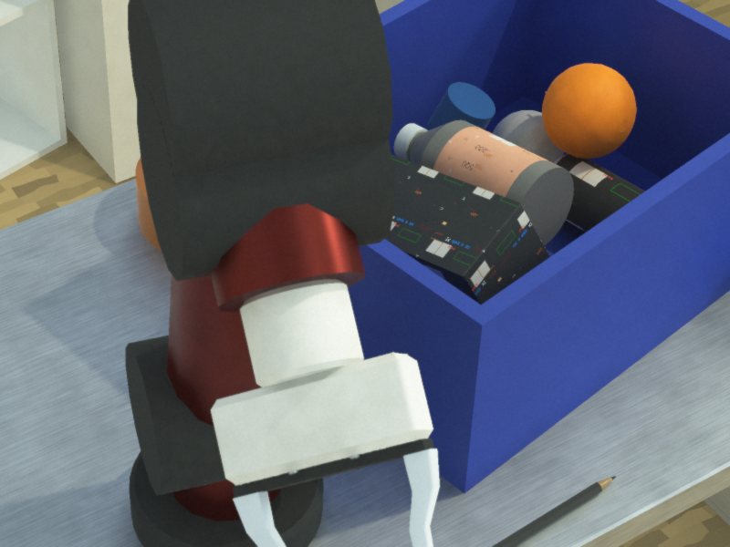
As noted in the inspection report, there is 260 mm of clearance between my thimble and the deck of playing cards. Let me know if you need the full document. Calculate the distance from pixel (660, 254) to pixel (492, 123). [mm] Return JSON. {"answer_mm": 326}
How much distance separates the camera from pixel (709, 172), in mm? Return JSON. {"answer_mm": 1359}
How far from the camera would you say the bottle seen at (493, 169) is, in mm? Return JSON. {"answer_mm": 1394}
